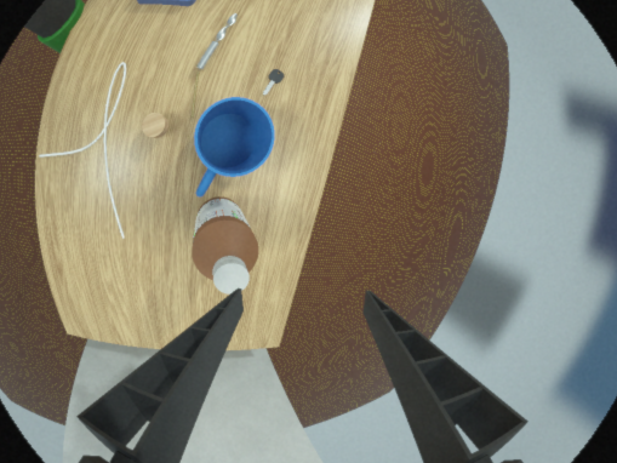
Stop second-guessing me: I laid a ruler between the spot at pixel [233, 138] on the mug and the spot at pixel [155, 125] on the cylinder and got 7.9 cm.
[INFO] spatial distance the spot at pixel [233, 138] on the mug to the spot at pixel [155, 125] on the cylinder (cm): 7.9
